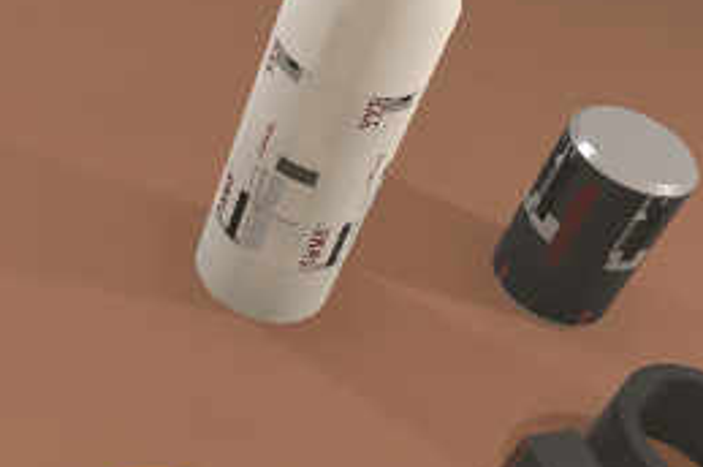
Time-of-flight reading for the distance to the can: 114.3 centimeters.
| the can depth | 114.3 centimeters |
